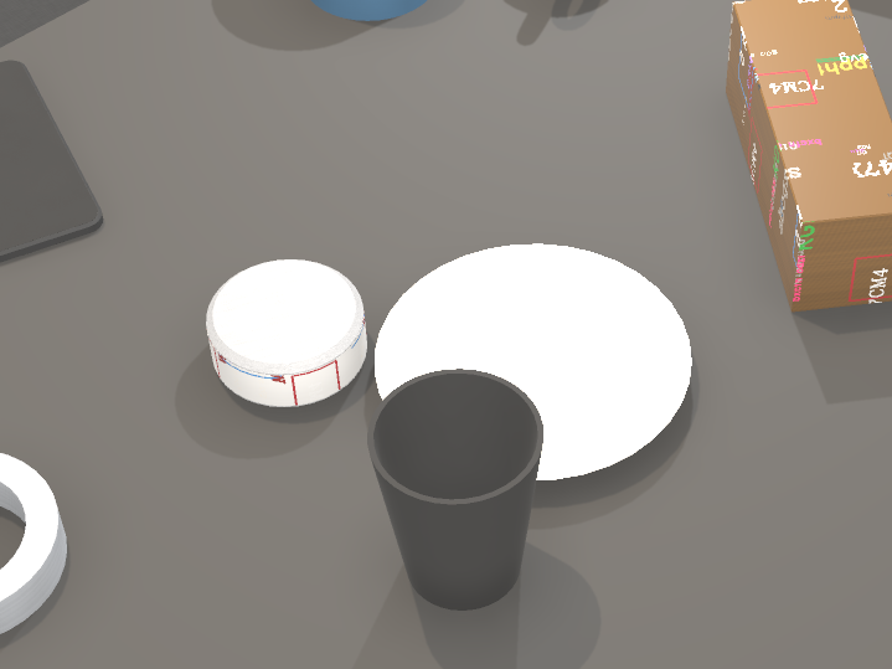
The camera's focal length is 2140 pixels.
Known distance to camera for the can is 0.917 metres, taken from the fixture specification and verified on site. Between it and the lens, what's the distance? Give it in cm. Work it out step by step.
Distance from the camera = 91.7 cm (given)
Answer: 91.7 cm
